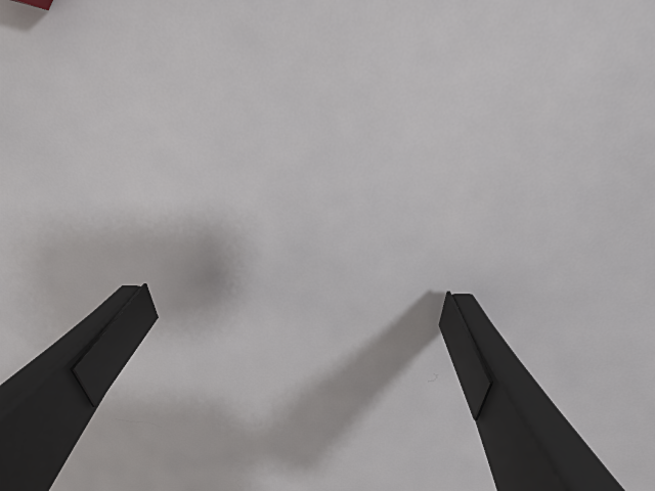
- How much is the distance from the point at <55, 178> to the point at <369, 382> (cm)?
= 12.5
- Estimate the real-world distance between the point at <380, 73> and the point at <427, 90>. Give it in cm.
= 1.3
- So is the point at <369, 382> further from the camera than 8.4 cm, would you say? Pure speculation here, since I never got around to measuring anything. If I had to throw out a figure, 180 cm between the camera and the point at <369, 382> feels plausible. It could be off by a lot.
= yes
